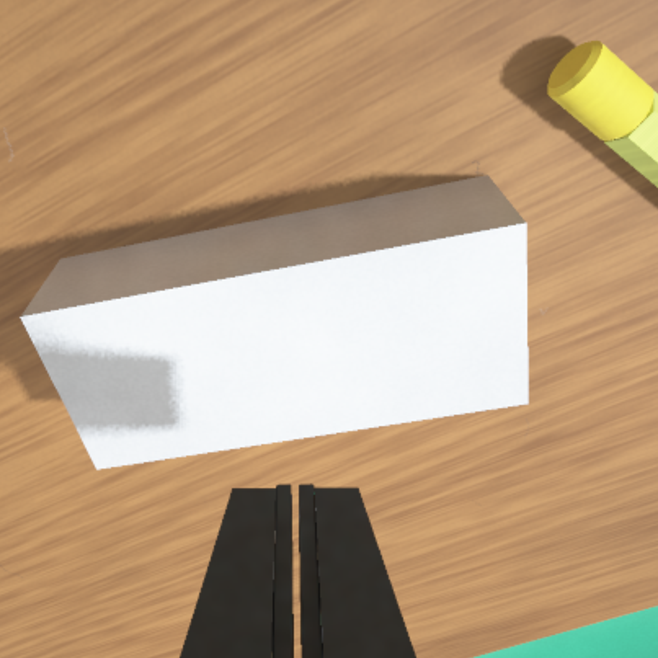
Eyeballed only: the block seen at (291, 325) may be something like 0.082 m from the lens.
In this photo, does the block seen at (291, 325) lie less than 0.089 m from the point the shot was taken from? no
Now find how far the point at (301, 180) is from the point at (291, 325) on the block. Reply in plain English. Roughly 0.028 m.
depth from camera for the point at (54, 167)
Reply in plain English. That's 0.113 m.
